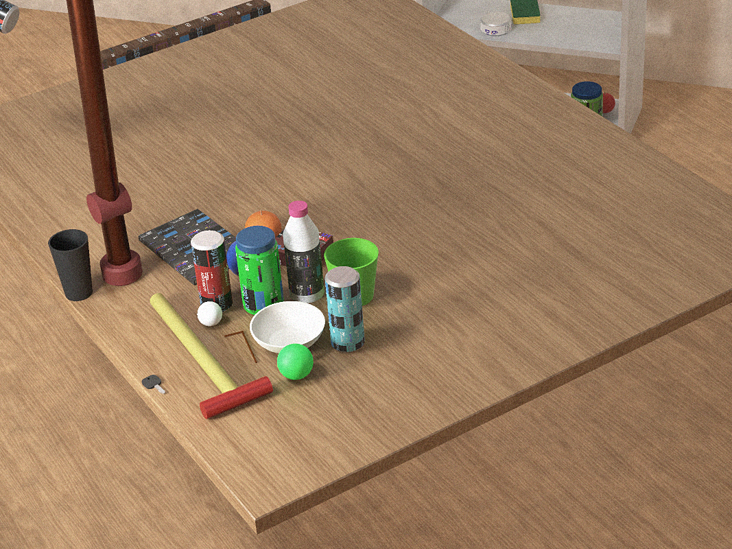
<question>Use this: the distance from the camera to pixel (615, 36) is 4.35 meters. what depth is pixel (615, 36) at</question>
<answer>4.35 meters</answer>
